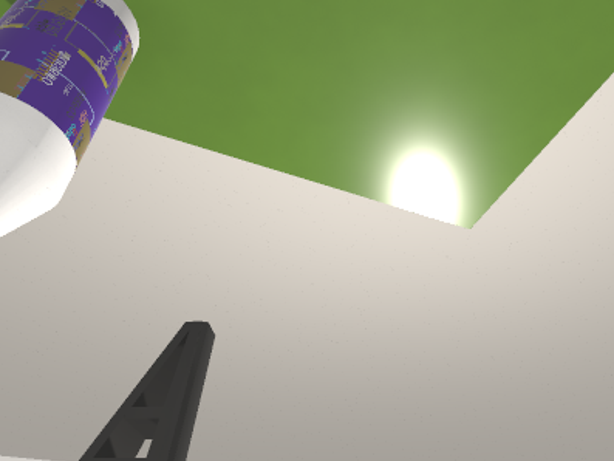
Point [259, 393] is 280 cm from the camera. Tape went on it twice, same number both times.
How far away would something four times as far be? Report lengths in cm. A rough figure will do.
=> That would be 1120 cm.
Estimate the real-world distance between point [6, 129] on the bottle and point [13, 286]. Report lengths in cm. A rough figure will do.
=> I get 213 cm.
